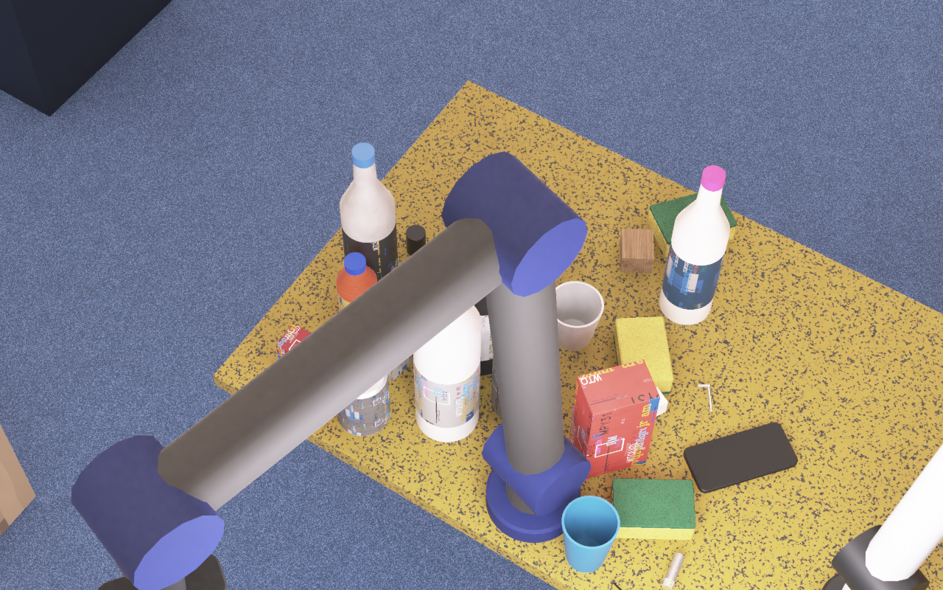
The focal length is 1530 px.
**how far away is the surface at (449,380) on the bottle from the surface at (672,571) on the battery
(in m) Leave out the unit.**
0.38

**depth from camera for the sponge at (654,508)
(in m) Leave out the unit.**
2.01

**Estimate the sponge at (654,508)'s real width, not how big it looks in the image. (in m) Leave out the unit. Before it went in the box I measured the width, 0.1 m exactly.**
0.1

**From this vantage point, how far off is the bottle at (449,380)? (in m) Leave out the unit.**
1.89

